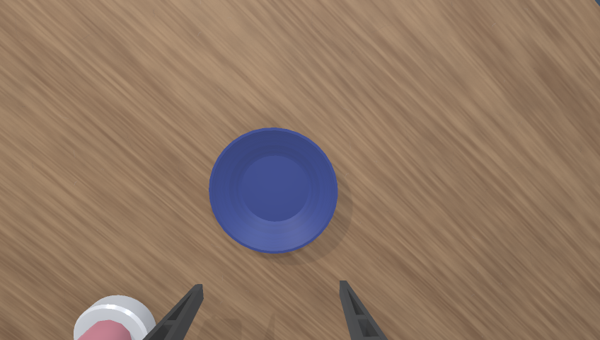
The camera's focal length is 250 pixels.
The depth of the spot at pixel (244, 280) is 310 millimeters.
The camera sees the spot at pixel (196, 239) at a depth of 302 millimeters.
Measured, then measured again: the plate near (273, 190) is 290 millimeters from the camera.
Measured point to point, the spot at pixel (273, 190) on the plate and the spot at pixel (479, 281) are 280 millimeters apart.
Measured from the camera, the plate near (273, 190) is 290 millimeters away.
